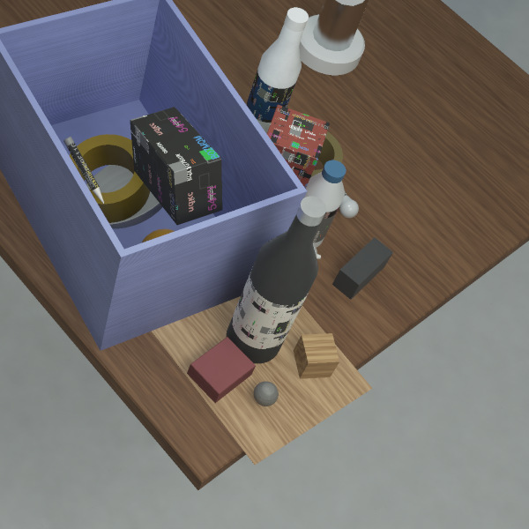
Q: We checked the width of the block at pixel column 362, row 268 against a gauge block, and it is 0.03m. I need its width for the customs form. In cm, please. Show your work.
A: Physical size ≈ 3.0 cm (given)
There's nothing to calculate: the width is 3.0 cm.
